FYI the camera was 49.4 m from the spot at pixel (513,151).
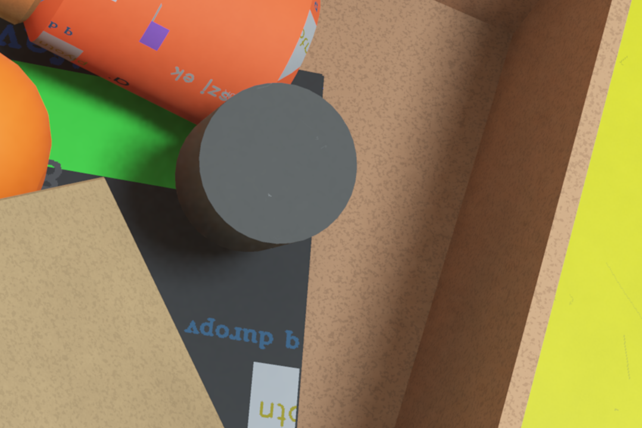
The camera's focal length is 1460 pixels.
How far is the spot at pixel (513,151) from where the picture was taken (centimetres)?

It looks closer to 49.4 centimetres, so I'd double-check that 49.4 m.

